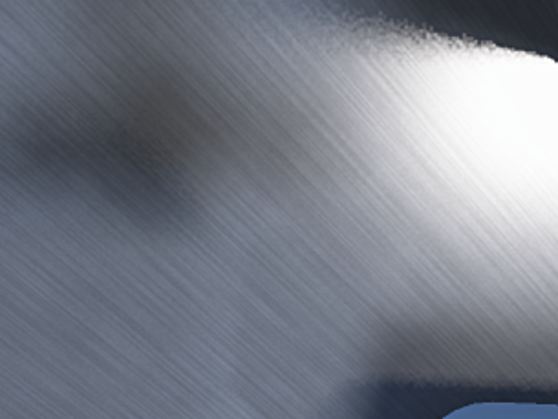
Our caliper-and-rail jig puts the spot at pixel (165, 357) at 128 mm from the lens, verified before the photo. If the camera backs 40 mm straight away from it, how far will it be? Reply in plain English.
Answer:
That would be 168 mm.
